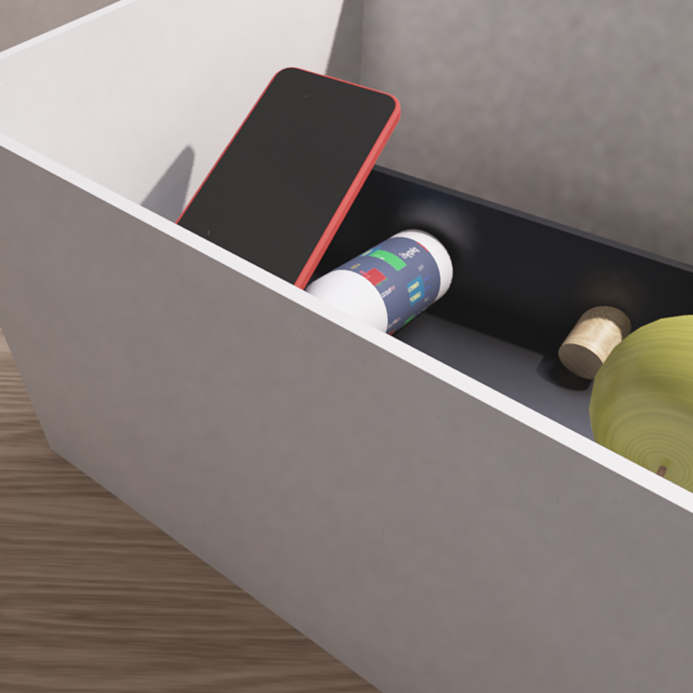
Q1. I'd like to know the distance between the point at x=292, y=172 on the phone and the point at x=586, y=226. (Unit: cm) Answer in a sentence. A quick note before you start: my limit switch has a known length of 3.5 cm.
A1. As the crow flies, the point at x=292, y=172 on the phone to the point at x=586, y=226 is 22.6 cm.

